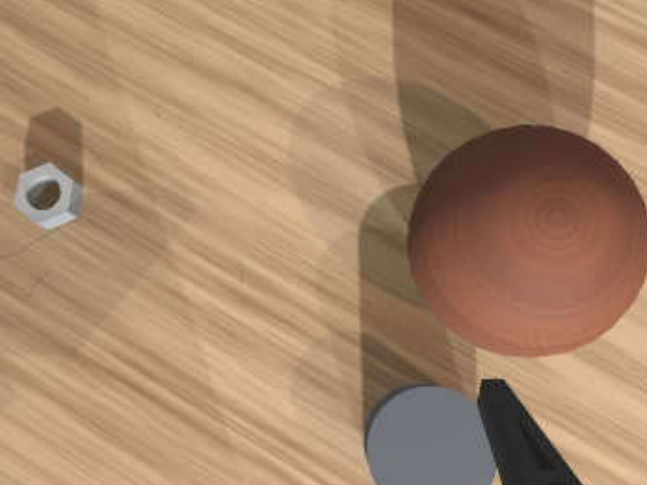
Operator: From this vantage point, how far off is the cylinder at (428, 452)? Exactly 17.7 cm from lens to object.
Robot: 17.7 cm
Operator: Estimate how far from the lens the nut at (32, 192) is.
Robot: ~21.1 cm
